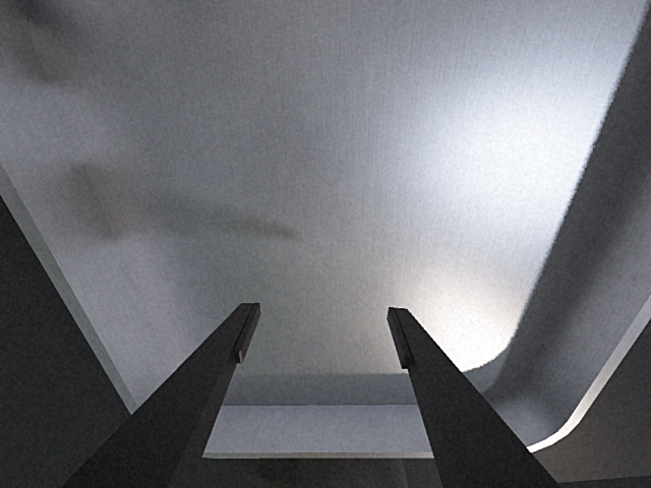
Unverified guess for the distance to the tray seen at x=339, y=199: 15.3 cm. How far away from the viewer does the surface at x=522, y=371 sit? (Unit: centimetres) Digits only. 19.2
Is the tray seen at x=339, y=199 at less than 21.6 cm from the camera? Yes
